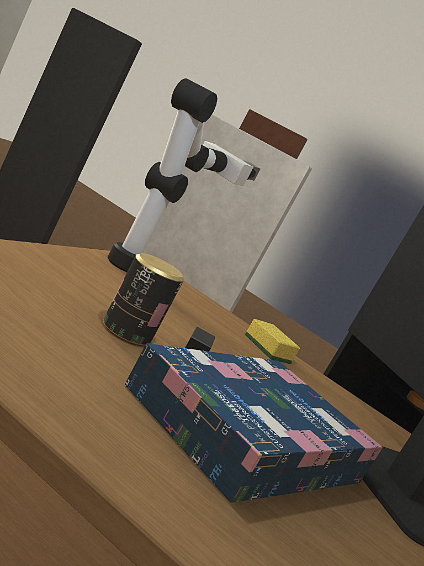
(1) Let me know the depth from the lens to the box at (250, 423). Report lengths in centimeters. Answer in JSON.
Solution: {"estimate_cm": 65.7}
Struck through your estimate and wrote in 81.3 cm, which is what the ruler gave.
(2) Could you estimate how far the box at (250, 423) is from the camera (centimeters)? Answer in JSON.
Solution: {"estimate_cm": 81.3}
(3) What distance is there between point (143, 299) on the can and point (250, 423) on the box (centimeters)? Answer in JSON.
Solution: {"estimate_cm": 31.5}
